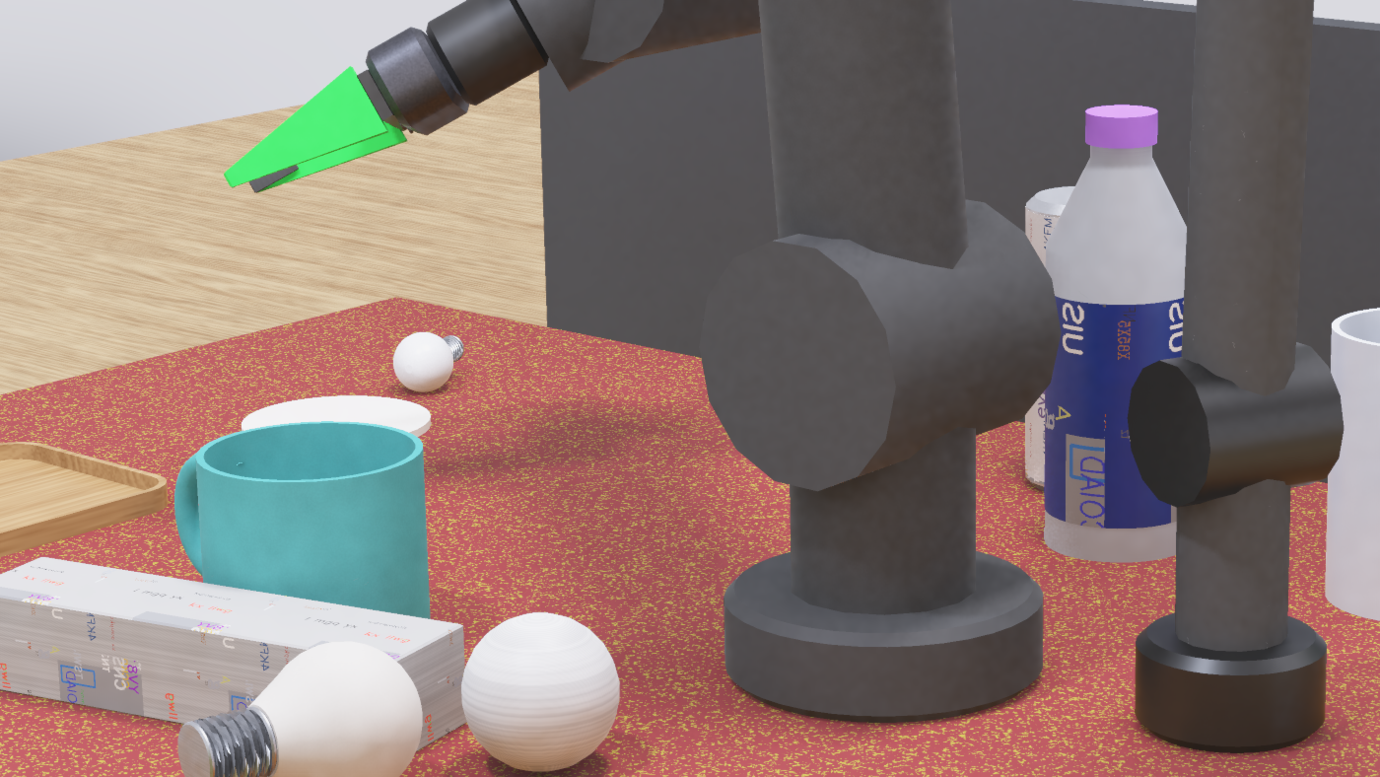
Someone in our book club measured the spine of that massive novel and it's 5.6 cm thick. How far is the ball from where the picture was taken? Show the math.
Actual size ≈ 5.6 cm
Edges: (470, 657), (610, 727)
Size in the image = √((610 - 470)² + (727 - 657)²) = 157 px
Focal length ≈ 3480 px
Distance from the camera = focal length · actual size / size in the image = 3480 · 5.6 / 157 = 124.1 cm
